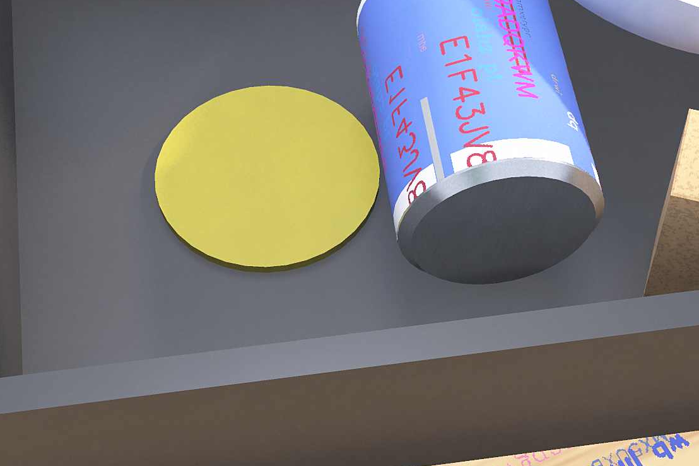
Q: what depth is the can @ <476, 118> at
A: I'd estimate 54.9 centimetres.
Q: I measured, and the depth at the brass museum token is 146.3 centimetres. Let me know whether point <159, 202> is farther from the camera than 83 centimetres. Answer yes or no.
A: no
